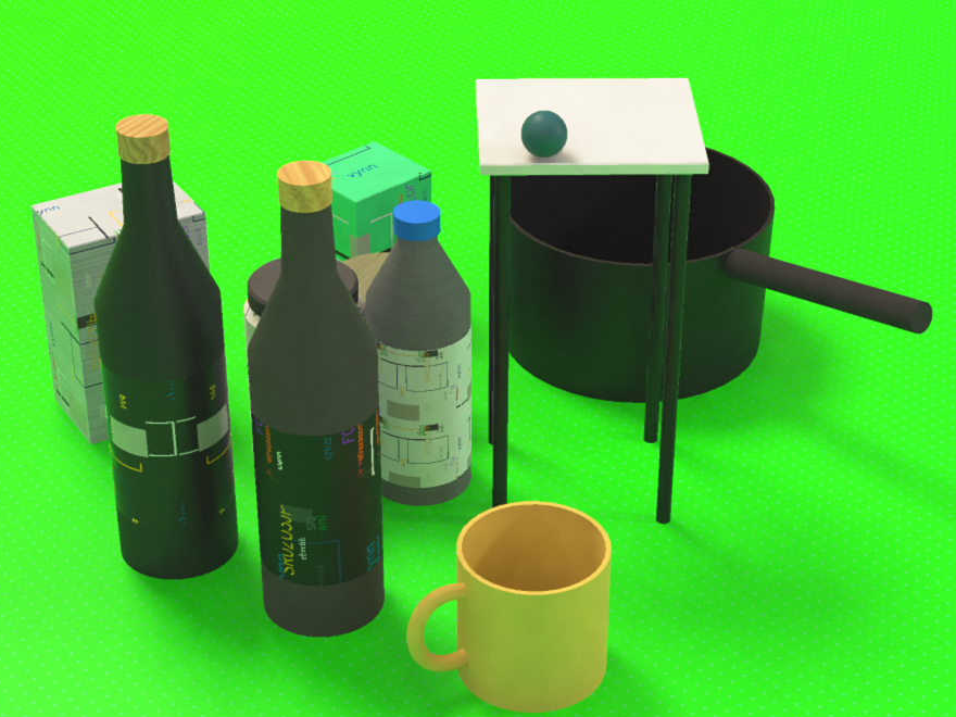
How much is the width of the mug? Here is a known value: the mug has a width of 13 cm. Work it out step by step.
Actual size = 13.0 cm, as given
There's nothing to calculate: the width is 13.0 cm.
